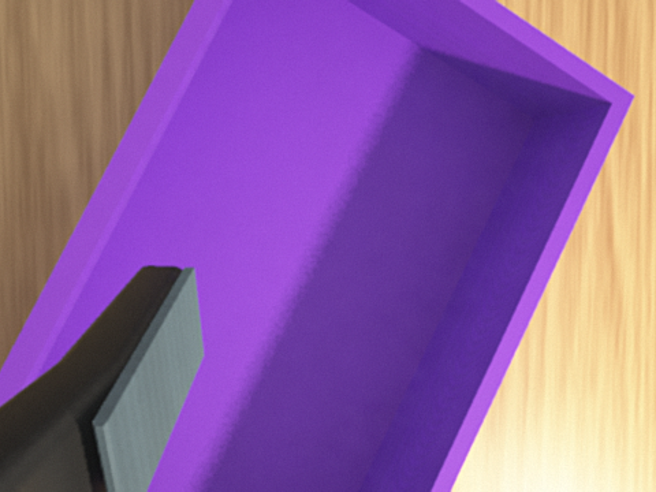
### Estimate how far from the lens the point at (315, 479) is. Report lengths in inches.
10.4 in.

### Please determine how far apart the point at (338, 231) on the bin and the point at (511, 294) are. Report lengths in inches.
2.8 in.

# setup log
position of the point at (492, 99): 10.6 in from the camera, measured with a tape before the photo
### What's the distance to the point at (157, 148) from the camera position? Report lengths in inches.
9.5 in.

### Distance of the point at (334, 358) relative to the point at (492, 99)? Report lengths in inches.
4.8 in.

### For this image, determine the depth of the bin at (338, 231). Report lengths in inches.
10.2 in.

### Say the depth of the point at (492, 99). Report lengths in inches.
10.6 in.

